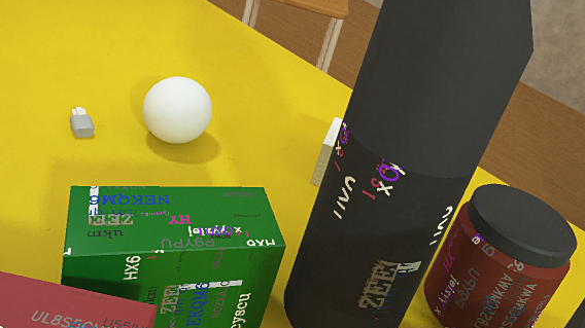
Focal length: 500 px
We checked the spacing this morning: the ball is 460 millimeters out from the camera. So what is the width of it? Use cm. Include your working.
Depth = 46.0 cm (your figure)
Edges: (142, 110), (211, 110)
Apparent size = 211 - 142 = 69 px
Physical size = depth * apparent size / focal length = 46.0 * 69 / 500 = 6.3 cm
